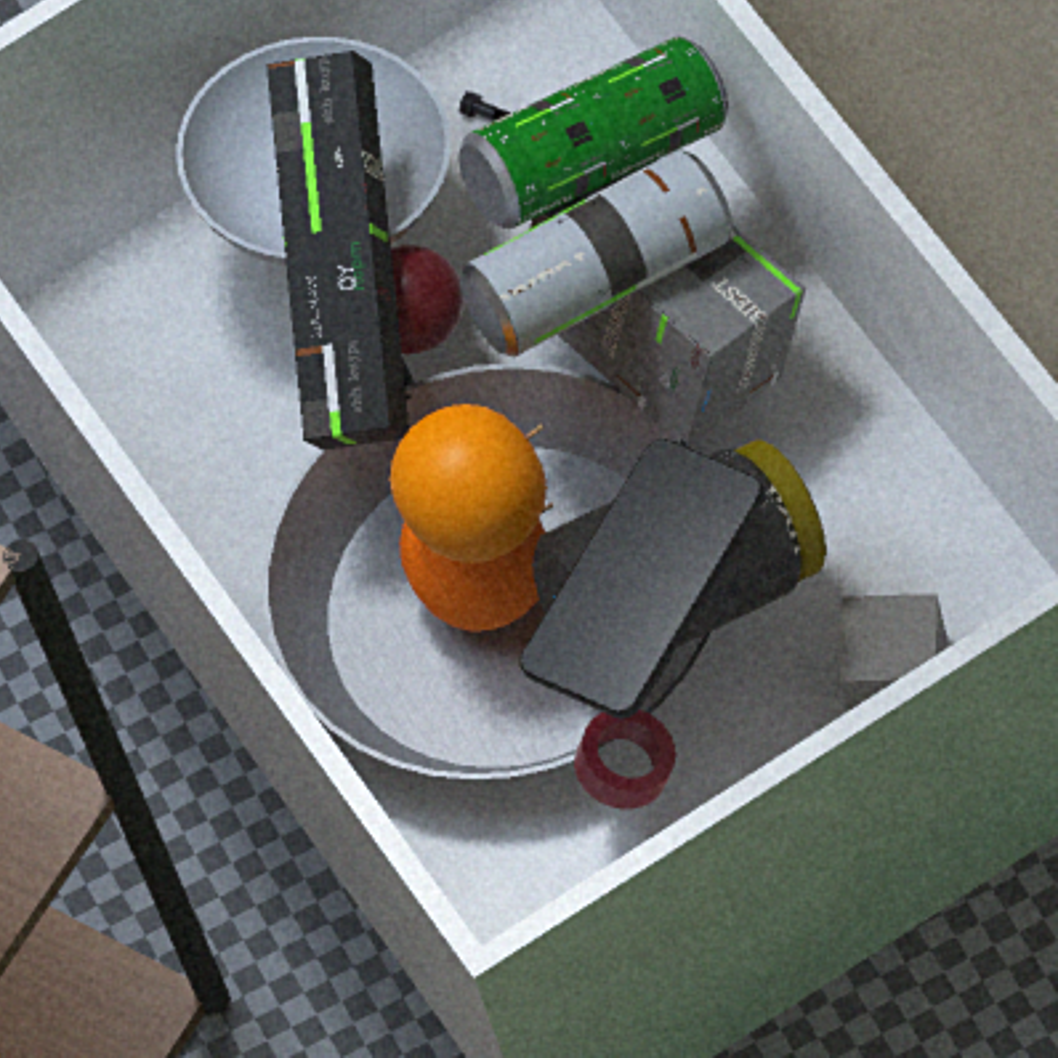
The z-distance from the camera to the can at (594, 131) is 13.8 feet.
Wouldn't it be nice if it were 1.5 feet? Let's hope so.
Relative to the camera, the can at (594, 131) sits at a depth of 13.8 feet.
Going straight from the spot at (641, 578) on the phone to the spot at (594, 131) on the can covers 0.8 feet.
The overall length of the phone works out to 0.5 feet.
